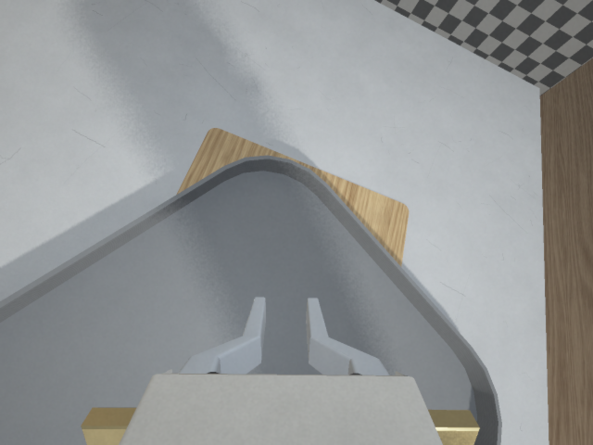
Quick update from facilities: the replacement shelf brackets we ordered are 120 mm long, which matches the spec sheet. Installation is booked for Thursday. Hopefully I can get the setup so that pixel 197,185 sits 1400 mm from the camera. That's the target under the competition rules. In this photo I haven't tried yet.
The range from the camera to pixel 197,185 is 256 mm.
